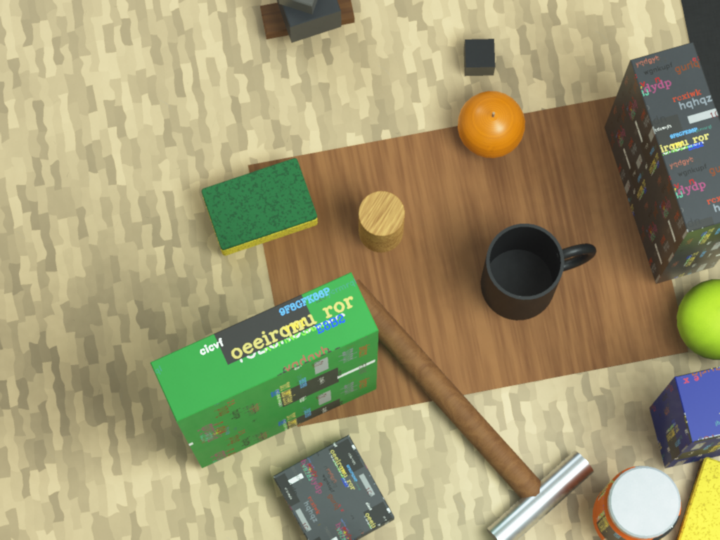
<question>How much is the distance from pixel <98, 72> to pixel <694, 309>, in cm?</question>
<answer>62</answer>
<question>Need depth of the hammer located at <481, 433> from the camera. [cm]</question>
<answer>215</answer>
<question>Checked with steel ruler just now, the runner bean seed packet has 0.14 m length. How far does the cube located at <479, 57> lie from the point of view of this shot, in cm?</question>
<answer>222</answer>
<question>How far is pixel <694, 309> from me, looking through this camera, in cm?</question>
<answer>214</answer>
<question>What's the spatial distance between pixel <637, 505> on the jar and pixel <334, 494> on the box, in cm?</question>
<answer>29</answer>
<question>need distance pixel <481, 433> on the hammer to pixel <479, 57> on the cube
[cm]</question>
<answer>36</answer>
